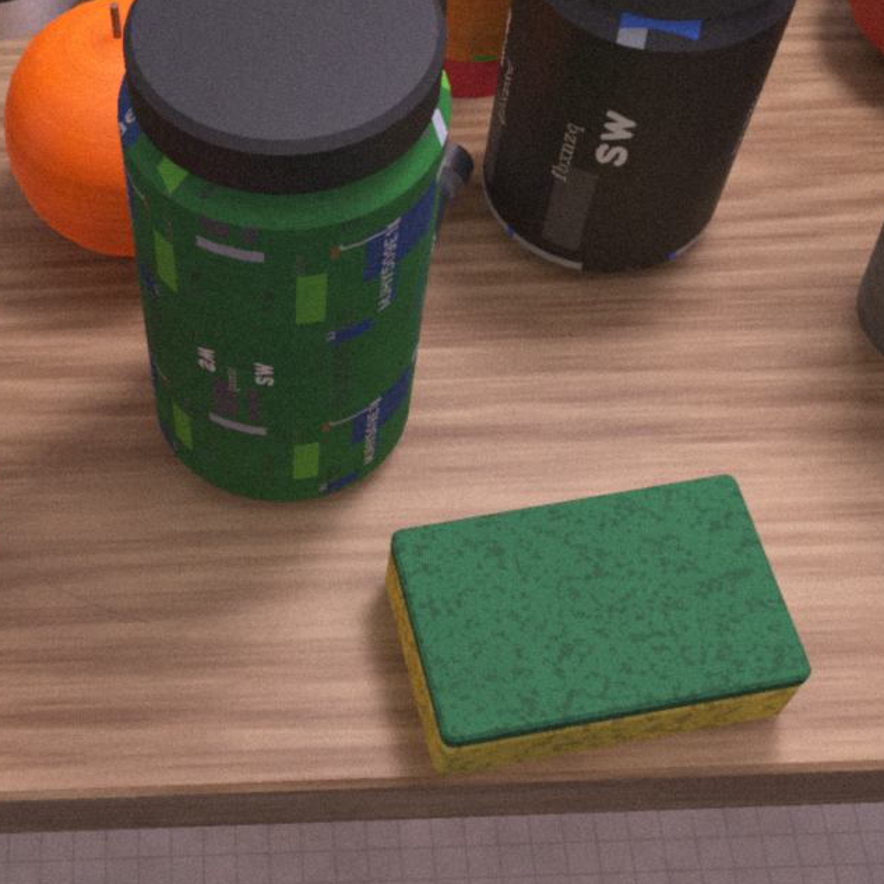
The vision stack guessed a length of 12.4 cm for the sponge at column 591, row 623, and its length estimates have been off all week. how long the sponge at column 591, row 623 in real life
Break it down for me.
Depth ≈ 35.4 cm
Endpoints: (406, 655), (778, 588)
Apparent span = √((778 - 406)² + (655 - 588)²) = 378 px
Focal length ≈ 1430 px
Physical span = depth · apparent span / focal length = 35.4 · 378 / 1430 = 9.4 cm
